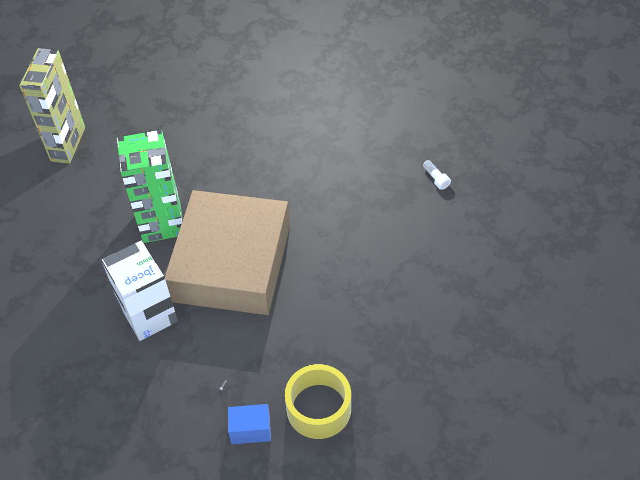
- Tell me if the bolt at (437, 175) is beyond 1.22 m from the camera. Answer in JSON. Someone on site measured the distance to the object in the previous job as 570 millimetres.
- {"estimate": true}
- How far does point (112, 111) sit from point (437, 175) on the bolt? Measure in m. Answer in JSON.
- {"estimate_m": 0.6}
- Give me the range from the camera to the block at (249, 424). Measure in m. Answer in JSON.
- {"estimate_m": 1.29}
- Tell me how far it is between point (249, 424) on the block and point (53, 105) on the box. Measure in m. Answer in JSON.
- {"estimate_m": 0.63}
